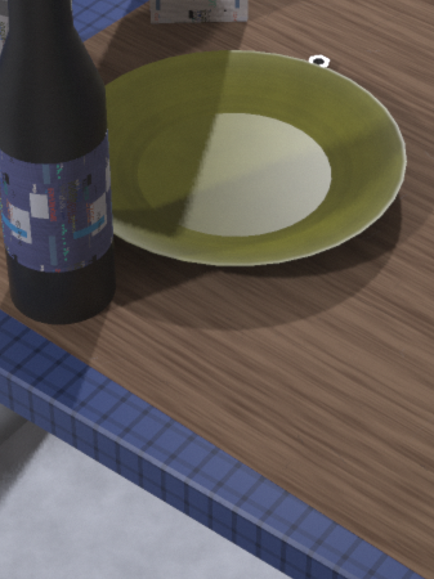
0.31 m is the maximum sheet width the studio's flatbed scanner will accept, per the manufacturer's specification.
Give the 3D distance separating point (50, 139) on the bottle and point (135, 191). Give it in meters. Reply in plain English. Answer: Measured in 3D, the distance from point (50, 139) on the bottle to point (135, 191) is 0.169 m.
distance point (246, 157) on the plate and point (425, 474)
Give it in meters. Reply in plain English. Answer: Measured point to point, point (246, 157) on the plate and point (425, 474) are 0.265 m apart.
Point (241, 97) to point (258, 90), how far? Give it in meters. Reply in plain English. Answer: The direct distance between point (241, 97) and point (258, 90) works out to 0.012 m.
